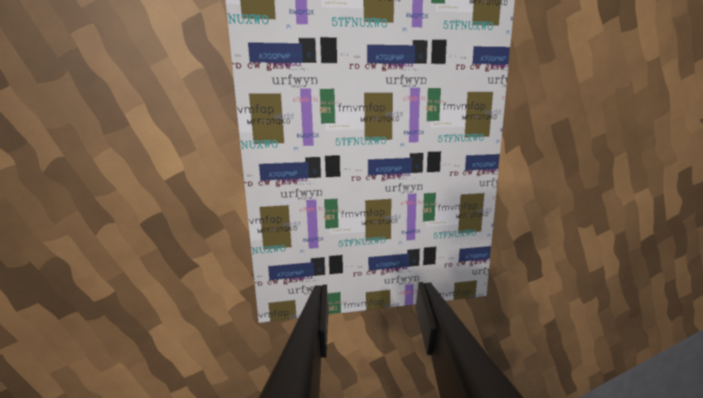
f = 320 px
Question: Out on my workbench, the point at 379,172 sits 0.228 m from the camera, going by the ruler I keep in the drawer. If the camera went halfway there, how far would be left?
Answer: 0.114 m

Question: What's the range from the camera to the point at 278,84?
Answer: 0.203 m

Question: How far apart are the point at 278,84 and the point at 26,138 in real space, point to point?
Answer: 0.148 m

